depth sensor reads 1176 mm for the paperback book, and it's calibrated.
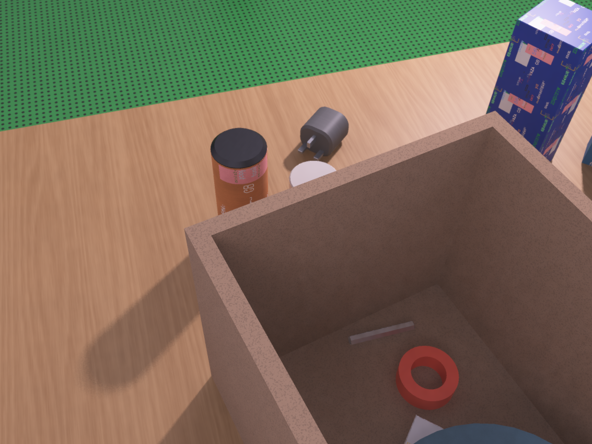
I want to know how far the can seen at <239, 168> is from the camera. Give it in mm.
About 579 mm

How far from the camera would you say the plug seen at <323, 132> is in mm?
About 742 mm

